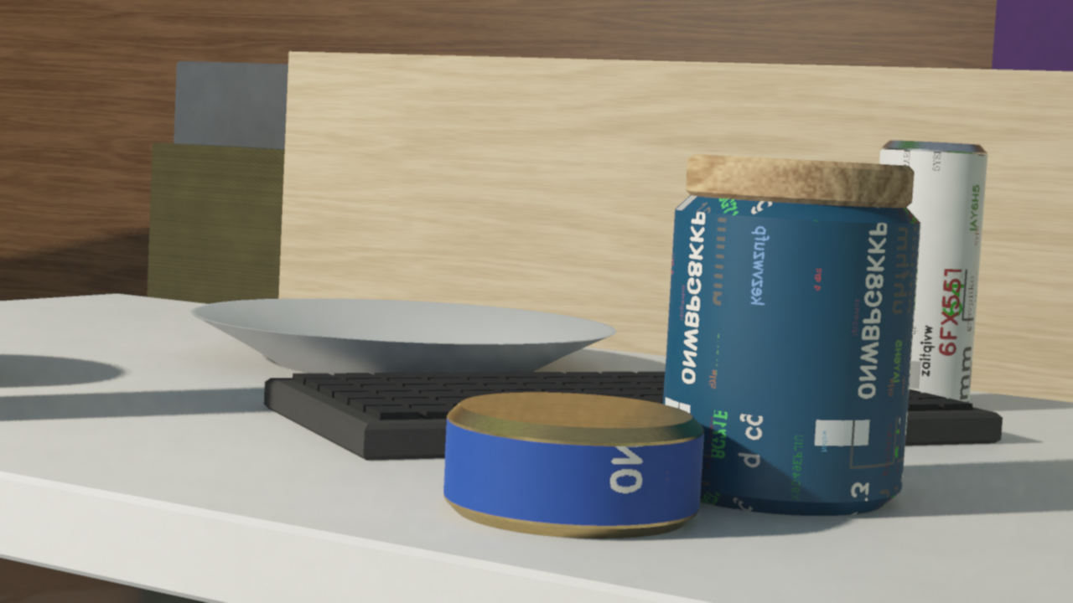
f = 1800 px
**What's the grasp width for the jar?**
About 8.5 cm

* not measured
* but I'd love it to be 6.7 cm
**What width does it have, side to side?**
About 8.5 cm

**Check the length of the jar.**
About 12 cm

